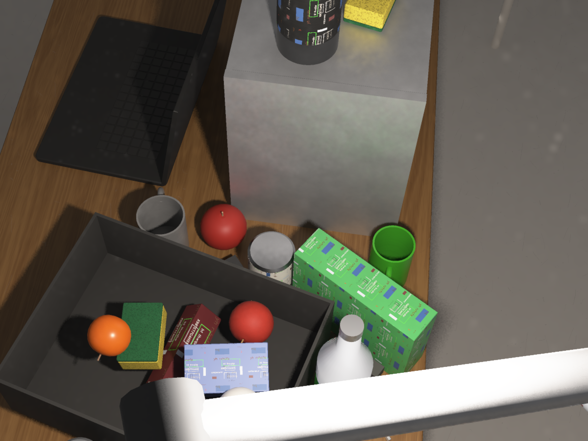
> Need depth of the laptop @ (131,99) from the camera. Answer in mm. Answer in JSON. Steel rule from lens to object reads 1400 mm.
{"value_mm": 1400}
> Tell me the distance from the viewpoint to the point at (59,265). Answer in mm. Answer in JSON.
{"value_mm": 1257}
